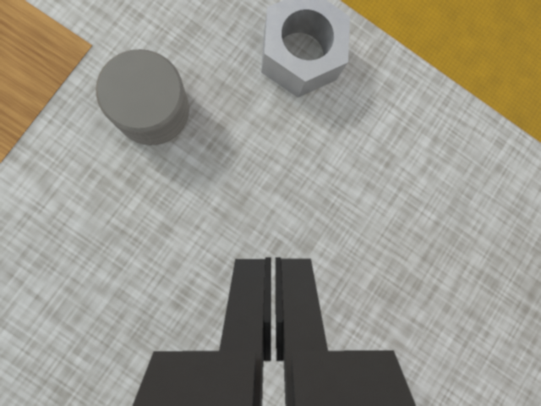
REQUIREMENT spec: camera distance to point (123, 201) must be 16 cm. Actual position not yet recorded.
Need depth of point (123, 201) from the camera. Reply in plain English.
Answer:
It's about 15.2 cm away.
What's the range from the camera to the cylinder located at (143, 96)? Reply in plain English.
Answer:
It's roughly 13.5 cm from the lens.
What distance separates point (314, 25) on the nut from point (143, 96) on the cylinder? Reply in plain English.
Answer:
Somewhere around 7.5 cm.
